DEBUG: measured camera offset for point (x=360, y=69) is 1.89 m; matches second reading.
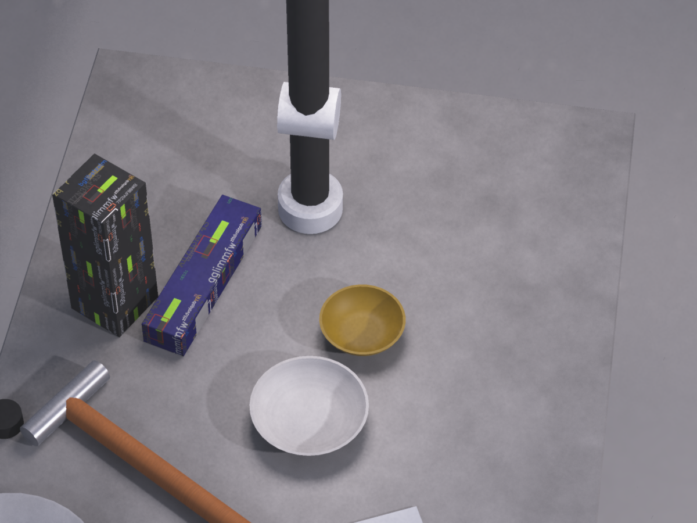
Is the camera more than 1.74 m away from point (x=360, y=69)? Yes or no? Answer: yes
